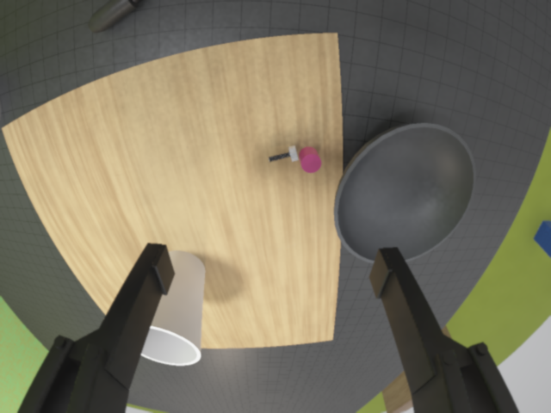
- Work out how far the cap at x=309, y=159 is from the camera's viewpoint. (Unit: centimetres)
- 19.3 cm
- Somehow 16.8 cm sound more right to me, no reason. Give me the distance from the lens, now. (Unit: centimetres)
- 19.3 cm
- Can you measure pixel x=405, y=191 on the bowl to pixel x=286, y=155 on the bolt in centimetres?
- 11.6 cm
